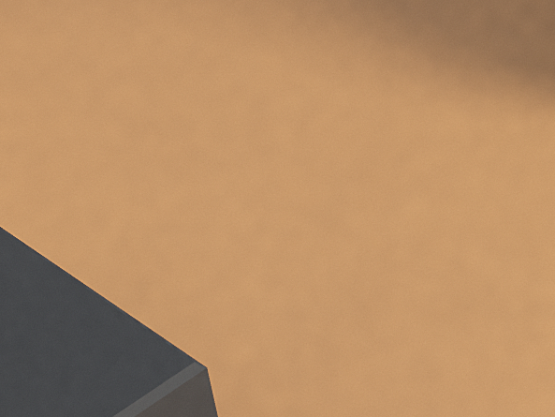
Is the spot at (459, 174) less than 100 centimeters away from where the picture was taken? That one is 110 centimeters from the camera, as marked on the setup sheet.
No
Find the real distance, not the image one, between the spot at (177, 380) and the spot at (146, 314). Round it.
17 centimeters
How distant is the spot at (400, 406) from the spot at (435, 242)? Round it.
9 centimeters
